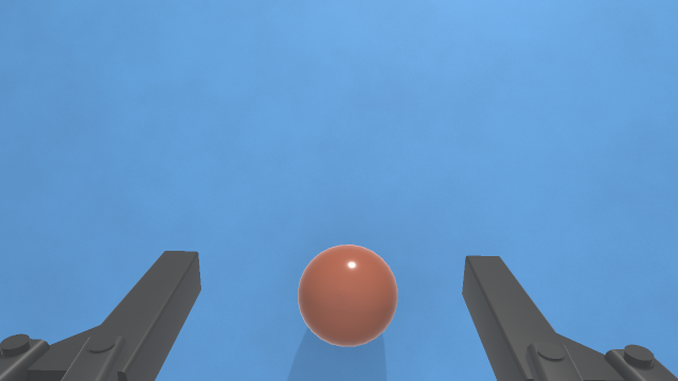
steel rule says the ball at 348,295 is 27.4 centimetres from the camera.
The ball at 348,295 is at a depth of 27.4 centimetres.
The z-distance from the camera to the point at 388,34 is 36.6 centimetres.
